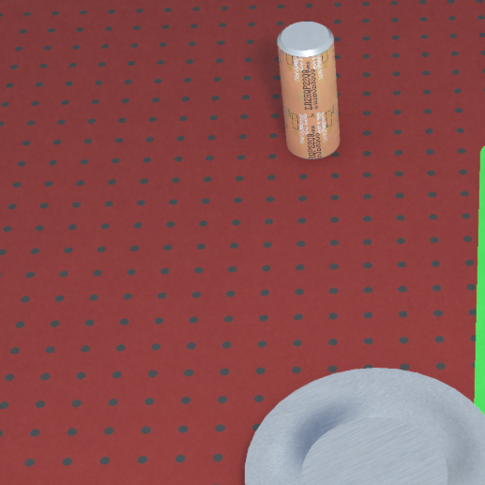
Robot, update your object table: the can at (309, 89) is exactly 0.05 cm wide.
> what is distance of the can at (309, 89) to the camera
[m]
1.48 m.
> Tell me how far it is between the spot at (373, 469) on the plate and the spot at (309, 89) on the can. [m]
0.4 m.
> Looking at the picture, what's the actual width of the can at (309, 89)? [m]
It looks closer to 0.05 m, so I'd double-check that 0.05 cm.
